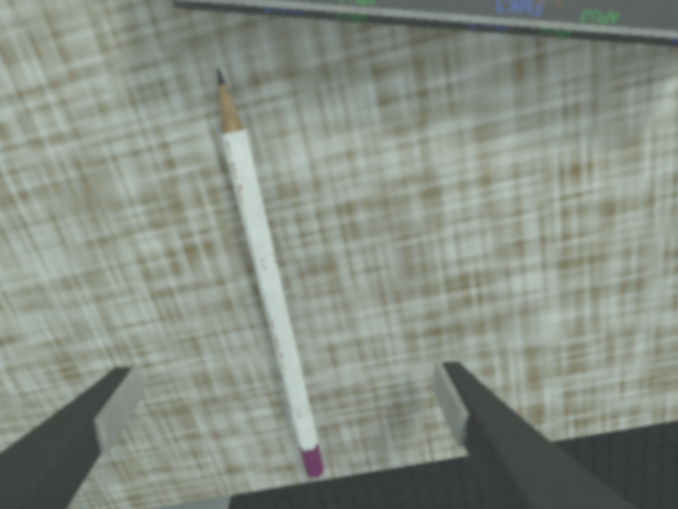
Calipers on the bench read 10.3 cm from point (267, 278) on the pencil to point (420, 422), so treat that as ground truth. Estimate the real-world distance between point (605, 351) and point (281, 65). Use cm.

I get 18 cm.

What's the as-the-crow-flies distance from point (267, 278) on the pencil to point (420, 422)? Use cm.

I'll go with the given 10.3 cm.

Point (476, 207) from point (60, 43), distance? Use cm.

16.3 cm

